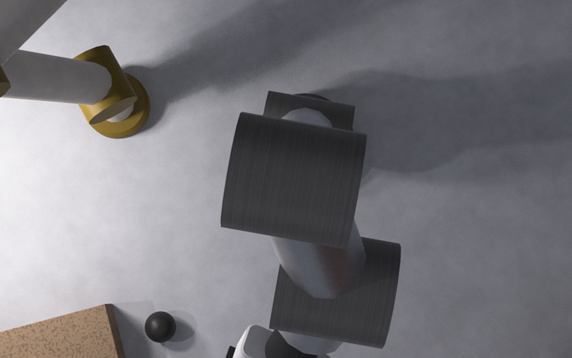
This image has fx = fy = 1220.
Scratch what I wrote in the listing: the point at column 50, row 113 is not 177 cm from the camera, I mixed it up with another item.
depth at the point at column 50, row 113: 171 cm.
